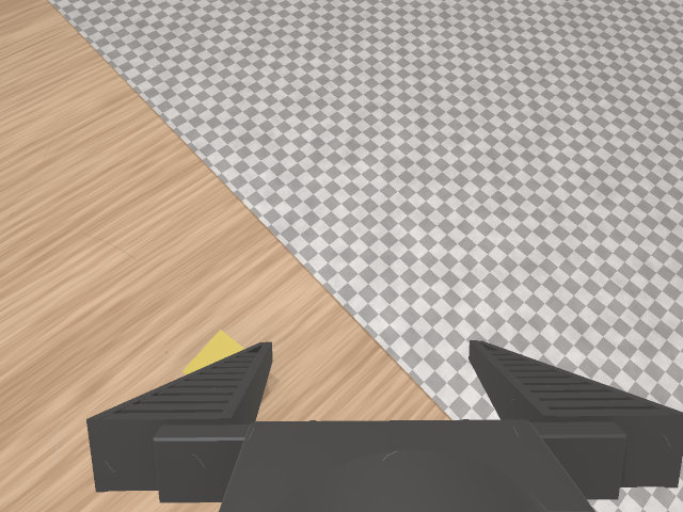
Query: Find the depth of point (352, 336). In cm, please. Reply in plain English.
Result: Roughly 29 centimeters.
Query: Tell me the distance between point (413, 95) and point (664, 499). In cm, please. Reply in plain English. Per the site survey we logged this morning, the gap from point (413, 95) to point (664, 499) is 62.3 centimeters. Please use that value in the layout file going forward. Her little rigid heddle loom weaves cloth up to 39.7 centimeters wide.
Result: 62.3 centimeters
